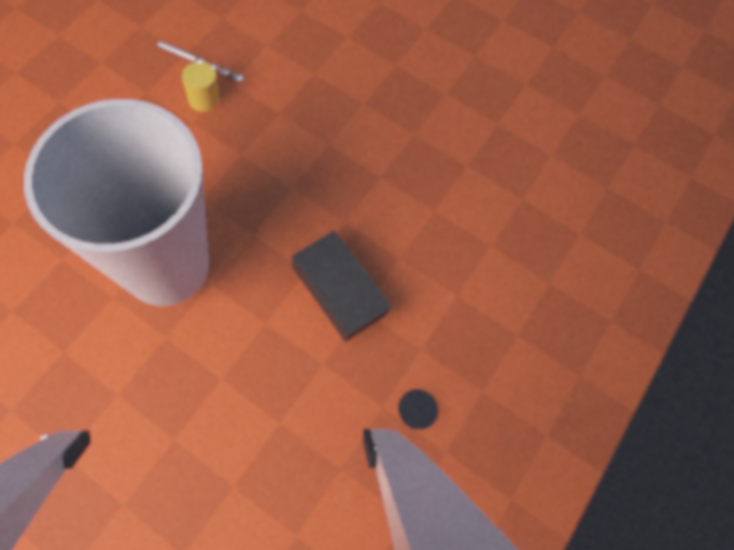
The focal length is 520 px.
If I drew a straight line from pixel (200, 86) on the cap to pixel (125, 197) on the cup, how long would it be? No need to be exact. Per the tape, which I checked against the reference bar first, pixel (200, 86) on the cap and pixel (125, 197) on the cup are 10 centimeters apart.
10 centimeters
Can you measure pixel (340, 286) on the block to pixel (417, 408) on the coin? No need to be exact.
8 centimeters
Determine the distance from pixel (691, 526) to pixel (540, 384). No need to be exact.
93 centimeters
